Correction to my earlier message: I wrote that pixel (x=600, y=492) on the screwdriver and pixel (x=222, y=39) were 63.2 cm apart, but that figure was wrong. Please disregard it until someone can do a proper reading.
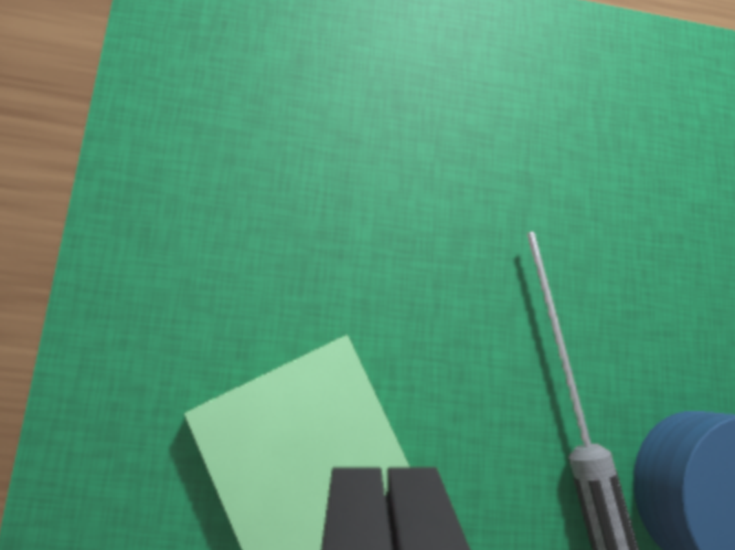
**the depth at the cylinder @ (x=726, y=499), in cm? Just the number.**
20

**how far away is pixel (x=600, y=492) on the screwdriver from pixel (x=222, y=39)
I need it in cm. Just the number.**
22.8

